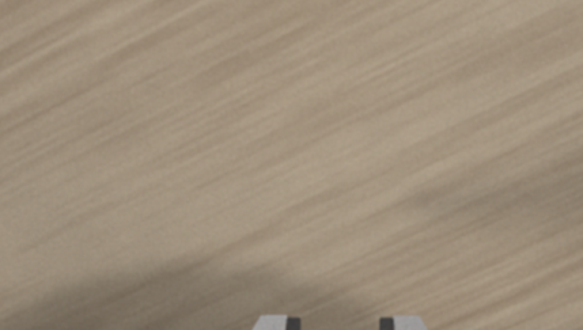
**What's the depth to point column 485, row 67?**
5.7 in

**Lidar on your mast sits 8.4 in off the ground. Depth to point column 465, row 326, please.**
6.6 in

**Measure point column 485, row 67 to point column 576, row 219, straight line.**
1.7 in

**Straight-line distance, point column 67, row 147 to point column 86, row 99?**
0.5 in

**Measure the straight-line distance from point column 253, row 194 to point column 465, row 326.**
2.4 in

